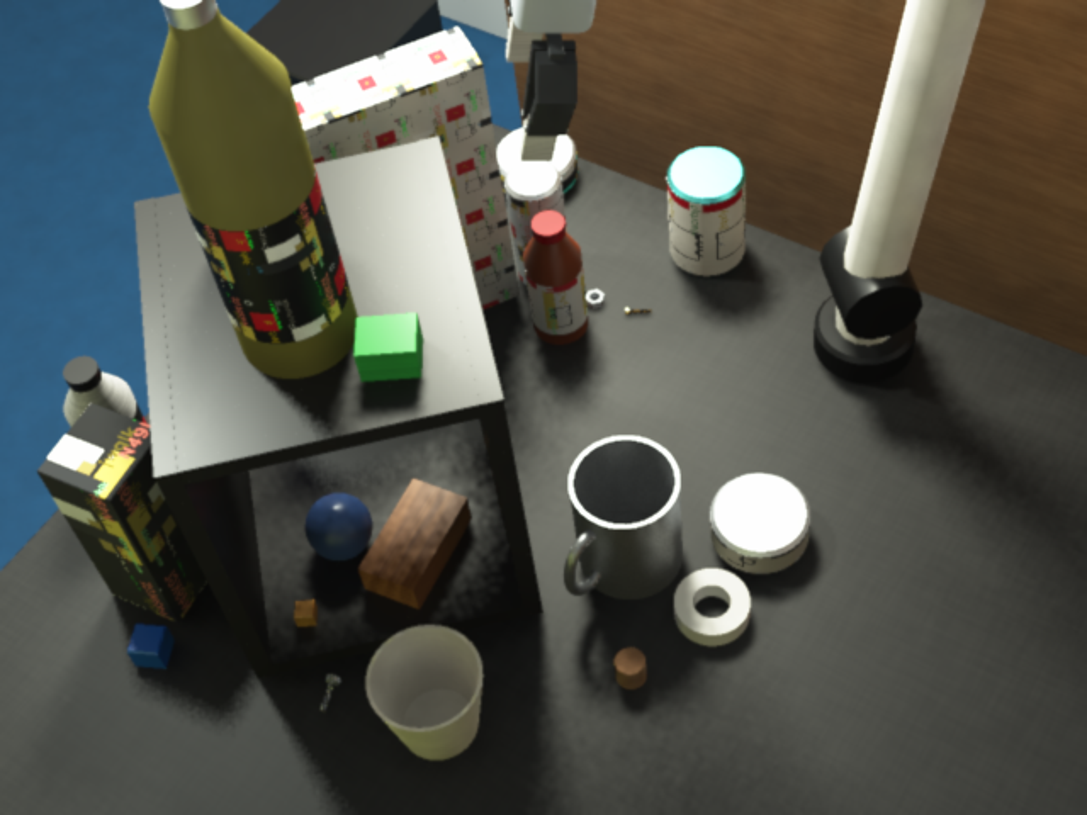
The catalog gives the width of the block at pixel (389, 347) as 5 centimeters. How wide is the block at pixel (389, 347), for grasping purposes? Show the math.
True size ≈ 5.0 cm (your figure)
There's nothing to calculate: the width is 5.0 cm.
